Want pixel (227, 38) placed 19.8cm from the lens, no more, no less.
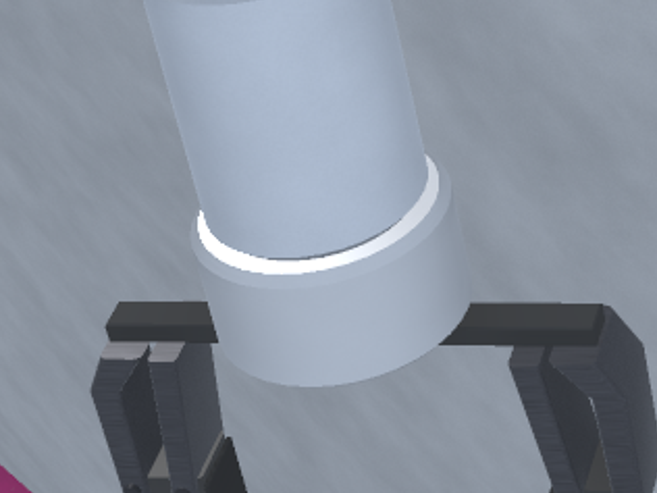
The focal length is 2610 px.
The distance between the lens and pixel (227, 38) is 58.6cm.
